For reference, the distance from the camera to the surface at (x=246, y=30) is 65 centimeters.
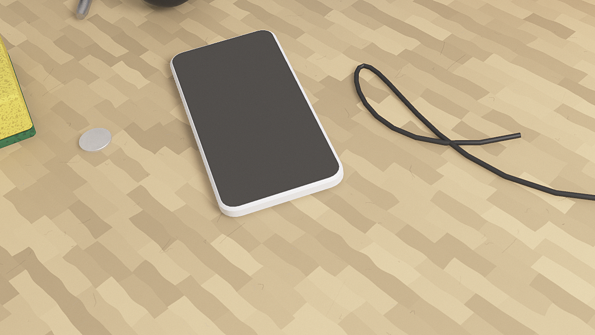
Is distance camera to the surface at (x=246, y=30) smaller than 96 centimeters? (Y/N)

Y

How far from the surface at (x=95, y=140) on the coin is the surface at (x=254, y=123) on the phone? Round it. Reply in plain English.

11 centimeters

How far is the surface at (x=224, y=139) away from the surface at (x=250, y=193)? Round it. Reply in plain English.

I get 5 centimeters.

